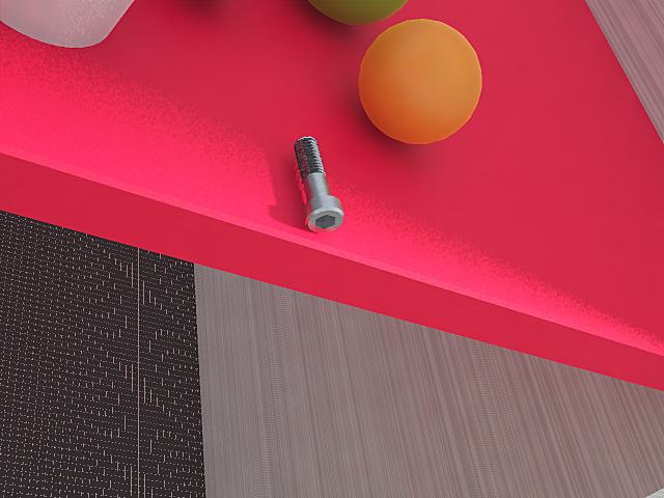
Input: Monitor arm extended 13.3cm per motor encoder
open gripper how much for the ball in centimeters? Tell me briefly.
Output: I'd estimate 5.5cm.
